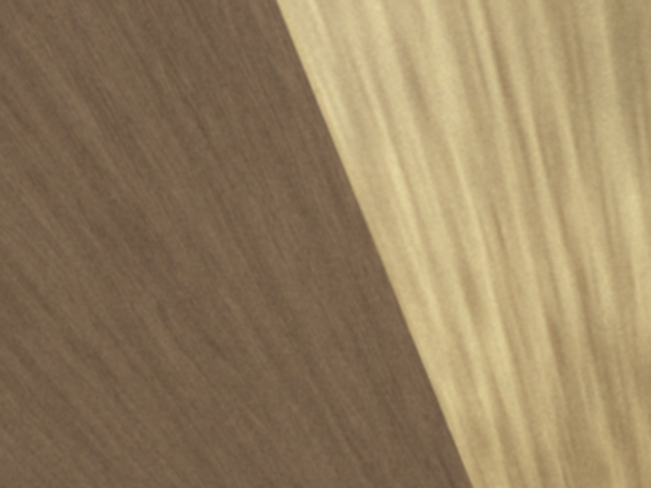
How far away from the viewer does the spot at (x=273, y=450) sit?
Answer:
175.8 centimetres
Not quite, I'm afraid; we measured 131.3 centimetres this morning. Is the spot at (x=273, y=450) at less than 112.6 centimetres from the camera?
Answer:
nope
